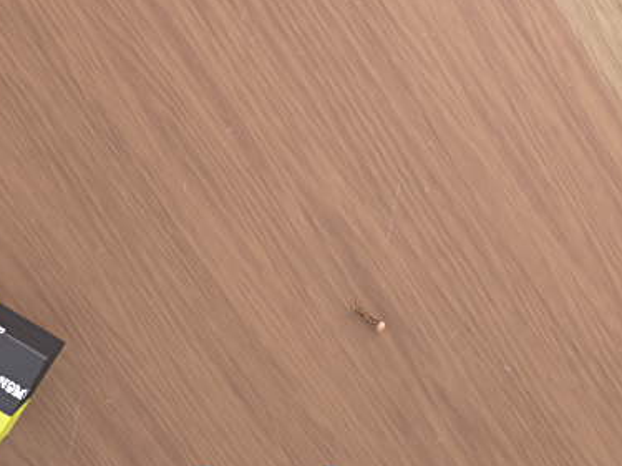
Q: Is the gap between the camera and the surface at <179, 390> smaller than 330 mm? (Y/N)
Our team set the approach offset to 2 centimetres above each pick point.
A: N
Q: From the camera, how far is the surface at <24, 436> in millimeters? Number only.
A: 392
